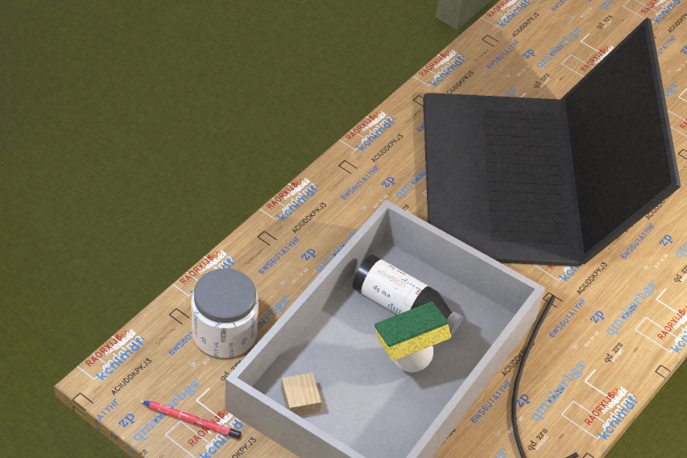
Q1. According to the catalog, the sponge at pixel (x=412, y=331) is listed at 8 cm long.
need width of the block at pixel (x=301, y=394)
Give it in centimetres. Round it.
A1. 4 cm

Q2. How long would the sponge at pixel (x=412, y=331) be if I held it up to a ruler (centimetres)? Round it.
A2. 8 cm

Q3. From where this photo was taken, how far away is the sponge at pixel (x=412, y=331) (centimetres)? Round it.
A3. 166 cm

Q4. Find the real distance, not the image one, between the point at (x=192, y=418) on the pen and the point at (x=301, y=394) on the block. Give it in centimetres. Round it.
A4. 13 cm

